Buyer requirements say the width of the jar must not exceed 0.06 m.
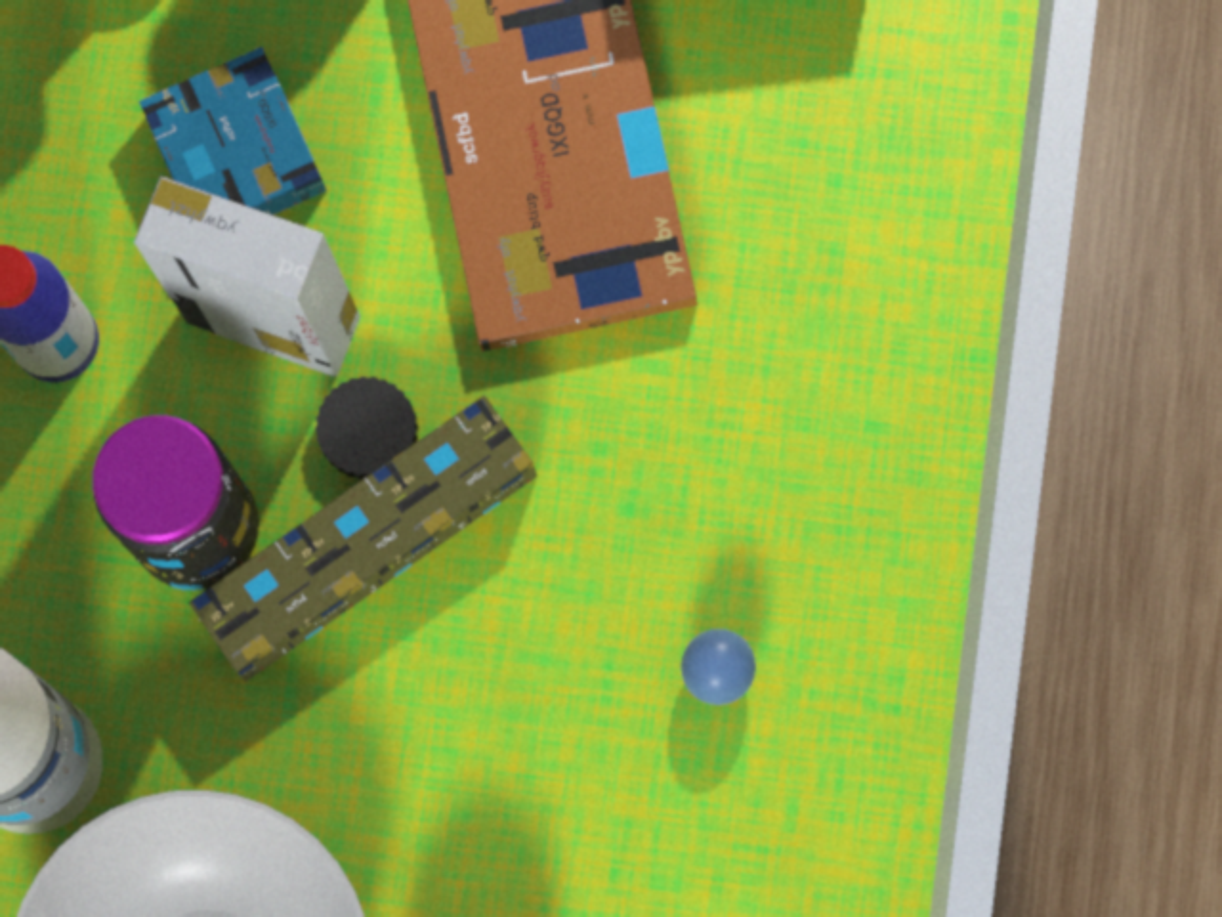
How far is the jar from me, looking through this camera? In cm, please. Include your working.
Real size ≈ 6.9 cm
Edges: (118, 540), (229, 461)
Size in pixels = √((229 − 118)² + (540 − 461)²) = 136 px
Focal length ≈ 3790 px
Depth = focal length × real size / size in pixels = 3790 × 6.9 / 136 = 192.3 cm
